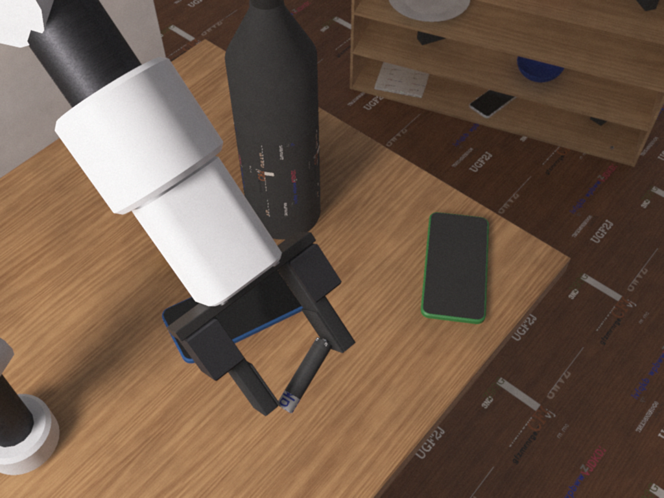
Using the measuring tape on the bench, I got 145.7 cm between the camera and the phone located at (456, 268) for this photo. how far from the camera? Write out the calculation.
Depth = 145.7 cm (given)
So the depth is 145.7 cm.
